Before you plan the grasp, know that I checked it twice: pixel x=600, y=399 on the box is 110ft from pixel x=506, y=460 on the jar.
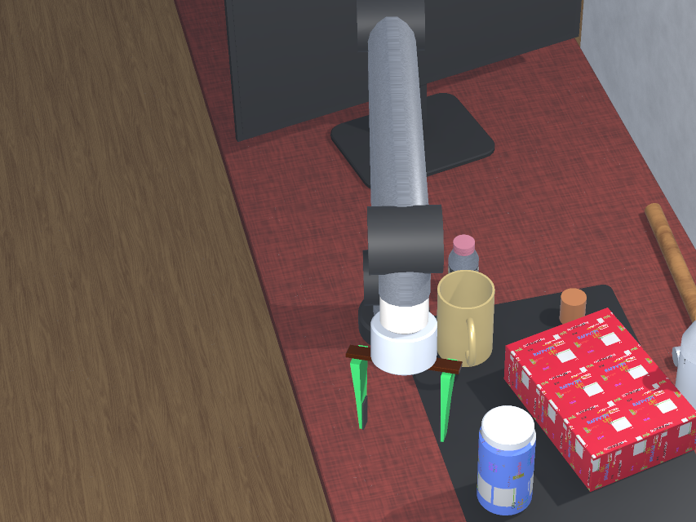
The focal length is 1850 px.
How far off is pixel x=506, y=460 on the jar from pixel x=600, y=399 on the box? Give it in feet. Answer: It looks closer to 0.6ft, so I'd double-check that 110ft.
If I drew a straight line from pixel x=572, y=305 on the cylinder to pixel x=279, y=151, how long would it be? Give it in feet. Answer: Approximately 1.9ft.
